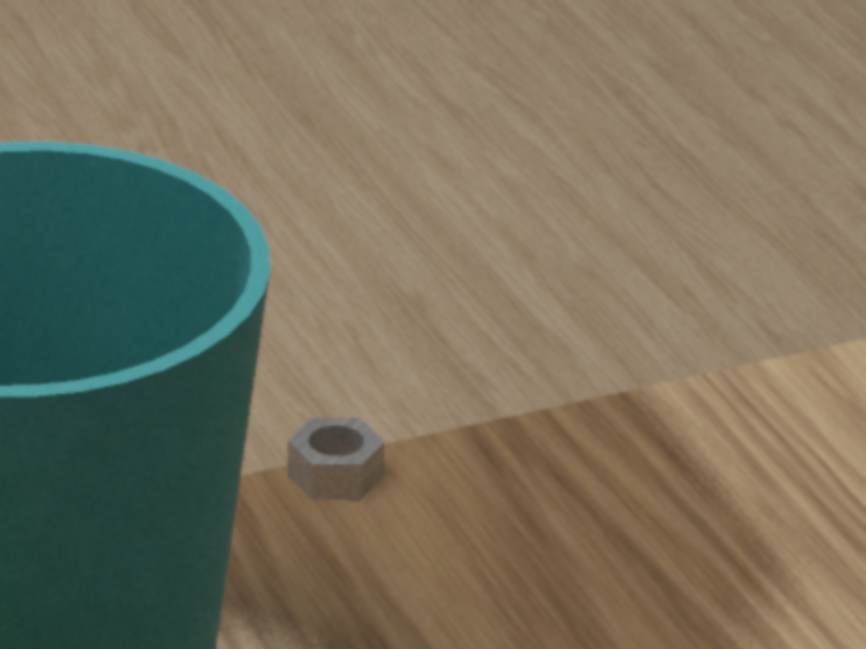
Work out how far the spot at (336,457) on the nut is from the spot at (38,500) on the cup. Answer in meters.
0.144
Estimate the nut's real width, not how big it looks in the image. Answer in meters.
0.018
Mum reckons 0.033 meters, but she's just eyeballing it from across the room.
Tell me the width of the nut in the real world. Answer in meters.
0.018
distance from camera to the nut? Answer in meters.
0.665
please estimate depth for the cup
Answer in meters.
0.533
